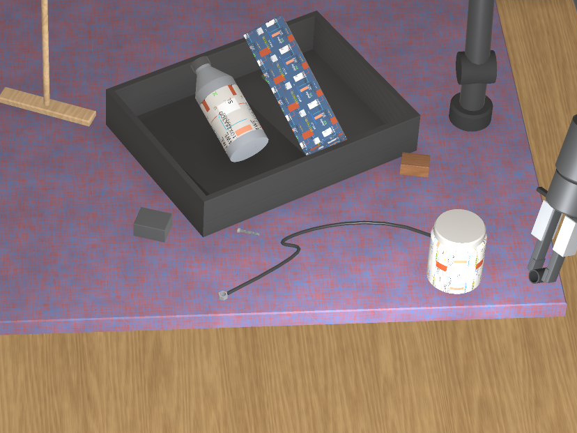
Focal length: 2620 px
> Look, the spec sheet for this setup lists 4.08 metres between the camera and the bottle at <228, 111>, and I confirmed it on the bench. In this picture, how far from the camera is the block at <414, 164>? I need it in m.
4.14
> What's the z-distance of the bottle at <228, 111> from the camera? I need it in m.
4.08
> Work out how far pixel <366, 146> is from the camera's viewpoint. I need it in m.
4.12
